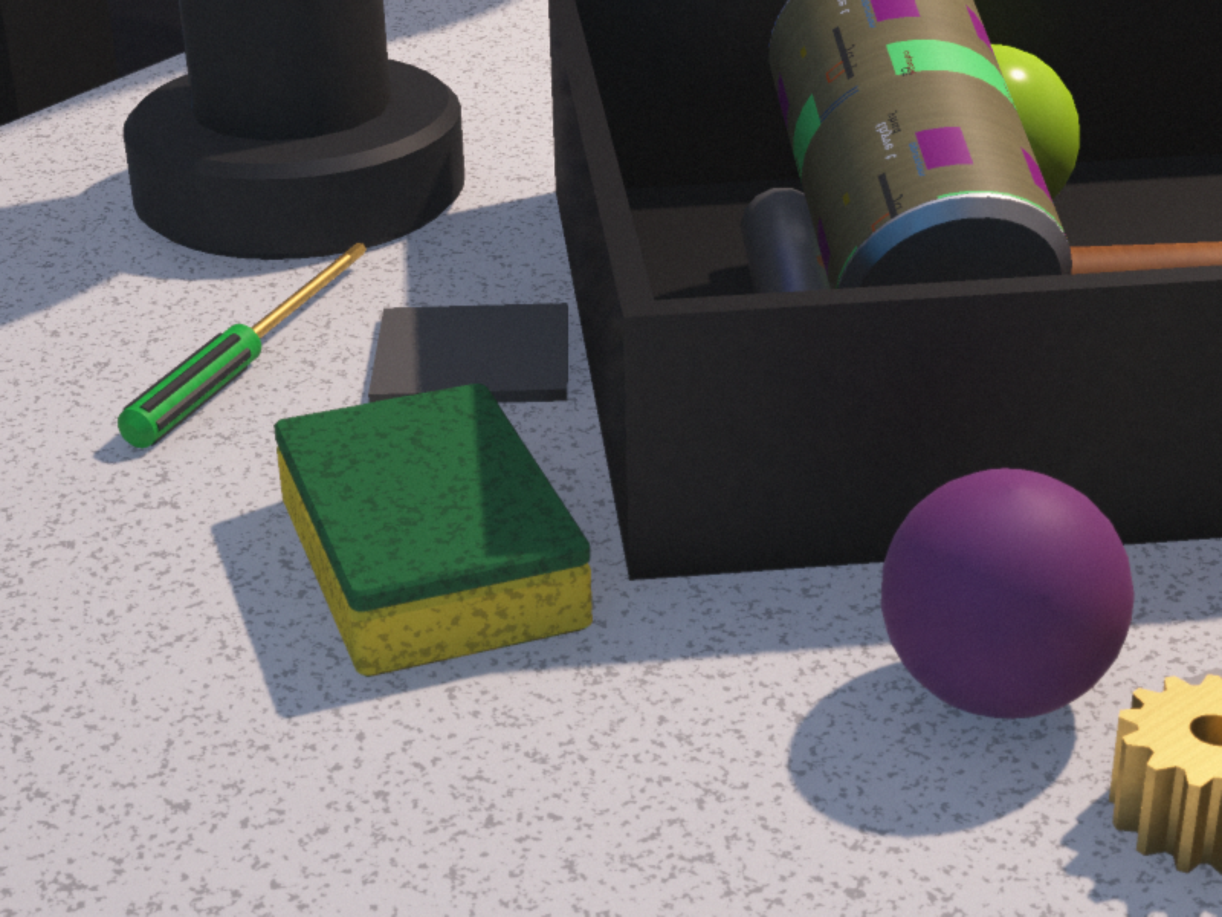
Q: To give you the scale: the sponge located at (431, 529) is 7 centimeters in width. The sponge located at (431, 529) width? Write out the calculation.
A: True size = 7.0 cm (given)
There's nothing to calculate: the width is 7.0 cm.
